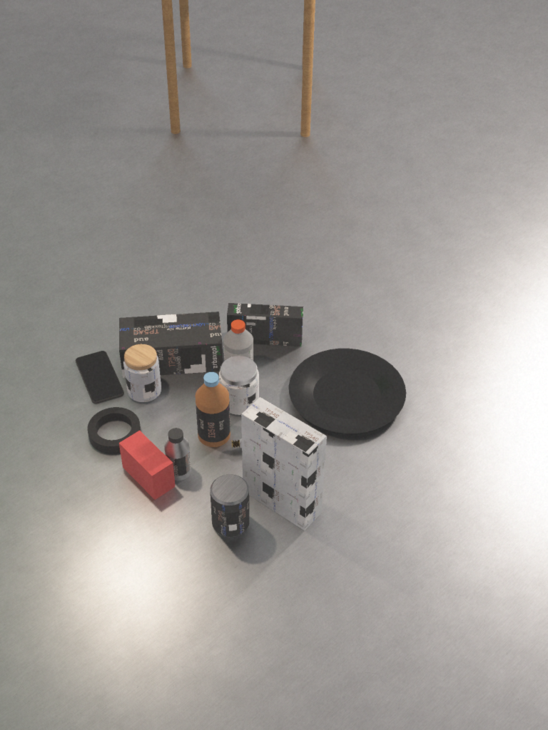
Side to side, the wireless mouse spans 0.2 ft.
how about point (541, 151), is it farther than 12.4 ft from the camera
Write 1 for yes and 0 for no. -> 0
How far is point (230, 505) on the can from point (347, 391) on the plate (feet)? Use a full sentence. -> In the real scene, point (230, 505) on the can and point (347, 391) on the plate are separated by 1.6 ft, point to point.
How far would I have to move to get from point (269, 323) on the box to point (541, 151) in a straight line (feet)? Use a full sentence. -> The segment joining point (269, 323) on the box and point (541, 151) has a length of 3.7 ft.
